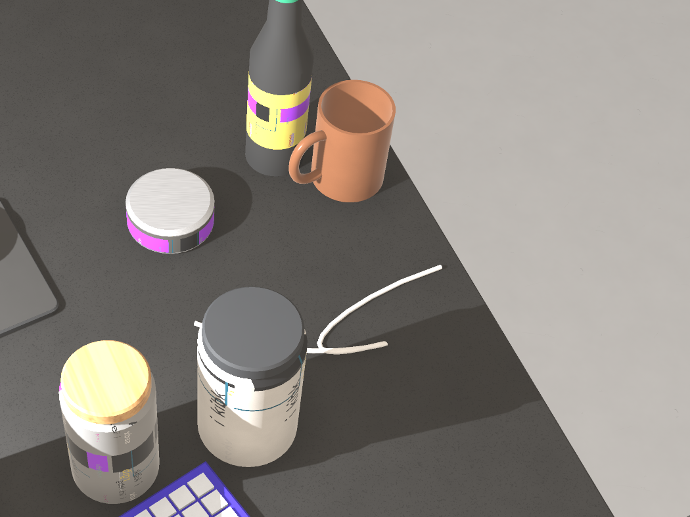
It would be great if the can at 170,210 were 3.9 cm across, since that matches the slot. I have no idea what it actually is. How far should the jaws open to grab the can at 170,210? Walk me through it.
Distance from the camera ≈ 119.5 cm
Opposite edges: (126, 210), (213, 210)
Apparent span = 213 - 126 = 87 px
Focal length ≈ 1260 px
Actual span = distance from the camera × apparent span / focal length = 119.5 × 87 / 1260 = 8.3 cm
